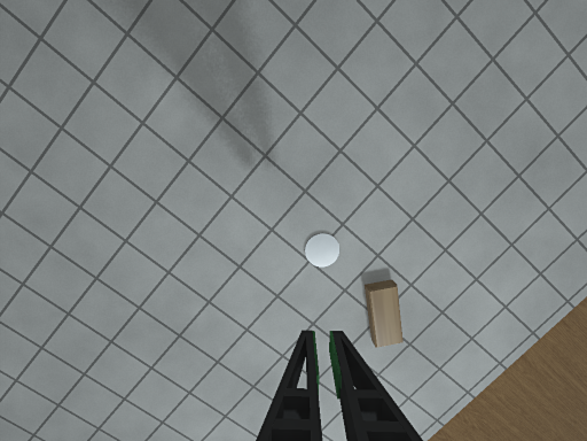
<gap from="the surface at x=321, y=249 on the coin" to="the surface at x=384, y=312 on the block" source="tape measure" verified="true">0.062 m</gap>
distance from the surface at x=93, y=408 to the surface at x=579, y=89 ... 0.405 m.
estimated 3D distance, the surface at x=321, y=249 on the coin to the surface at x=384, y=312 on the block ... 0.062 m.
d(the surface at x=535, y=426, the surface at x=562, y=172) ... 1.594 m.
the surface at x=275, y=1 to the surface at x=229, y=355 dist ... 0.233 m.
